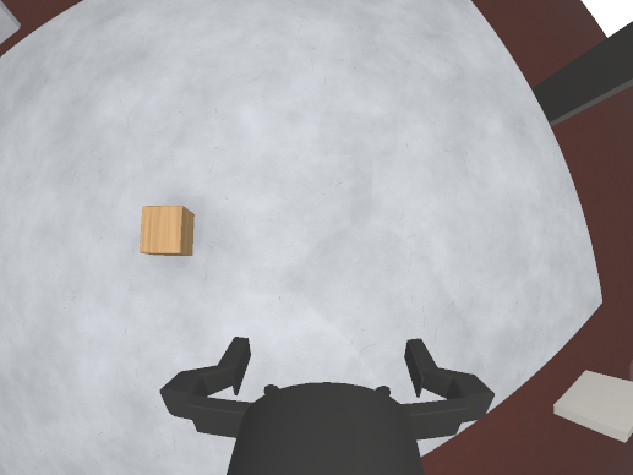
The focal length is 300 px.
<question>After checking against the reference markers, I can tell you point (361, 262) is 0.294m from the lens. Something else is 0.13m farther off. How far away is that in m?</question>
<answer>0.424m</answer>
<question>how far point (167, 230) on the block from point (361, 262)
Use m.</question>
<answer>0.183m</answer>
